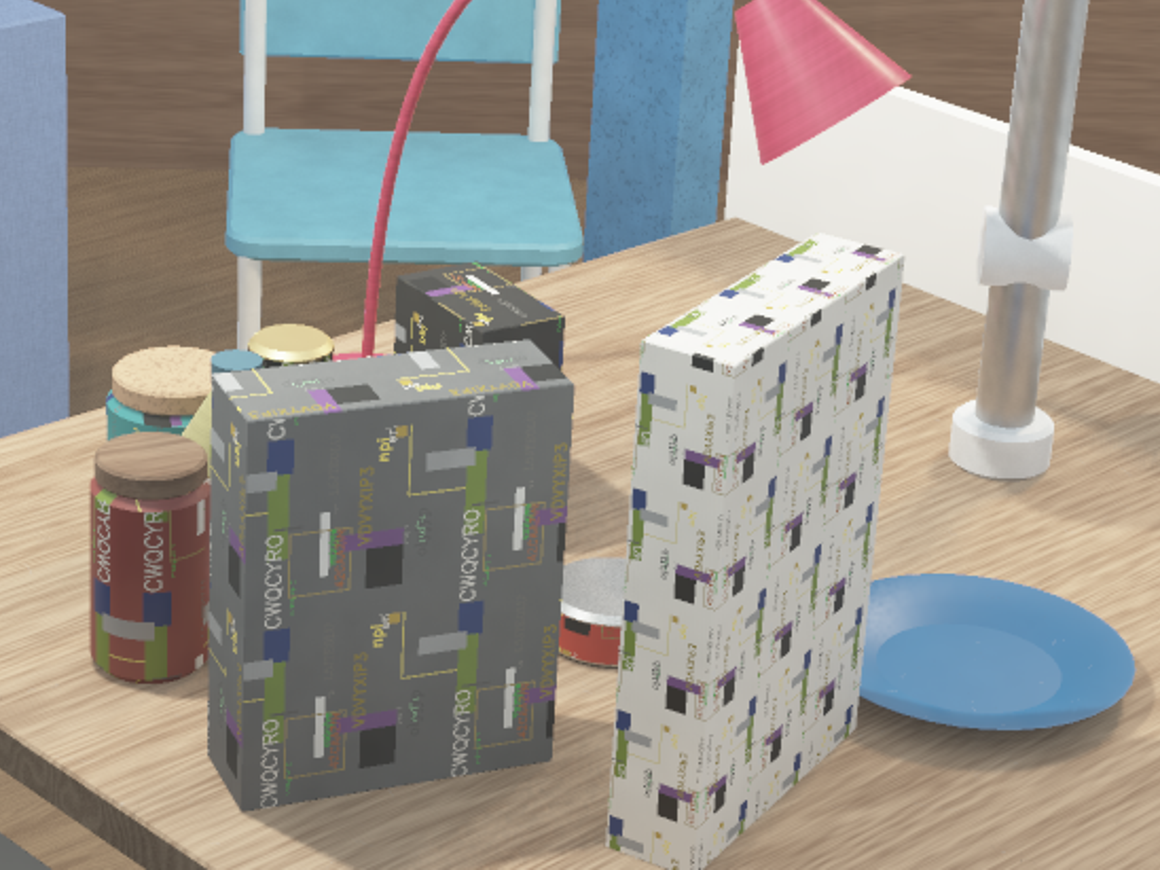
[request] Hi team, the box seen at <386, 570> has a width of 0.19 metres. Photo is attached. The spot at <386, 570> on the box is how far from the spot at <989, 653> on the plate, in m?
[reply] 0.42 metres
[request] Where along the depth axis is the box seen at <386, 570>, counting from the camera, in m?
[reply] 1.65 metres
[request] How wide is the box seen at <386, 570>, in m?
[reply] 0.19 metres
